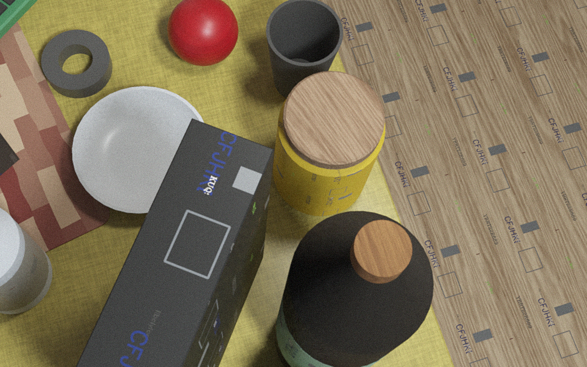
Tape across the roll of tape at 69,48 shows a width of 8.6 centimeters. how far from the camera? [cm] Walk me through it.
Actual span: about 8.6 cm (your figure)
Edge pixels: (44, 74), (108, 53)
Apparent span = sqrt((108 - 44)^2 + (74 - 53)^2) = 67 px
Focal length: about 800 px
Distance = focal length * actual span / apparent span = 800 * 8.6 / 67 = 102.7 cm
